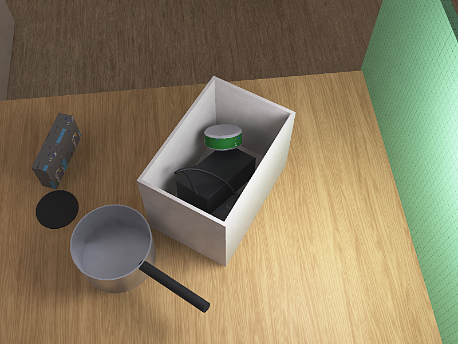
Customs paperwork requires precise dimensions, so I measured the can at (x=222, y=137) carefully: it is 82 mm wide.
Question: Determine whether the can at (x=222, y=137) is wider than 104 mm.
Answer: no

